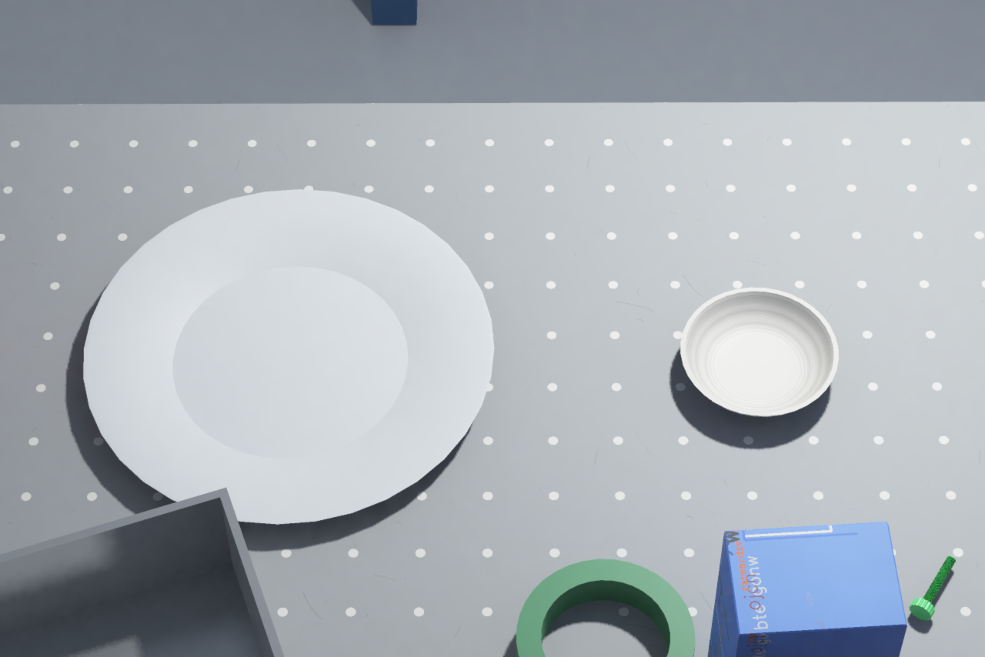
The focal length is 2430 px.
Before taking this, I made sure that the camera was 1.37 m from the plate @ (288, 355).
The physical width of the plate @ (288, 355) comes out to 0.23 m.
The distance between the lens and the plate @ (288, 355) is 1.37 m.
